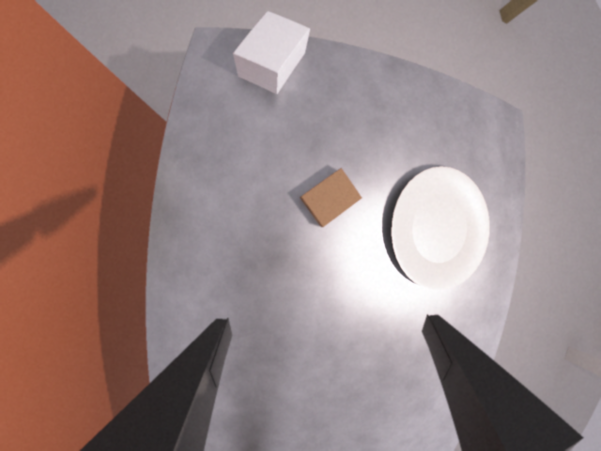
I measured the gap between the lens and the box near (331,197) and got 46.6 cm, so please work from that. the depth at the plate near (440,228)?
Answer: 51.5 cm.
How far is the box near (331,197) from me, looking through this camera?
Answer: 46.6 cm.
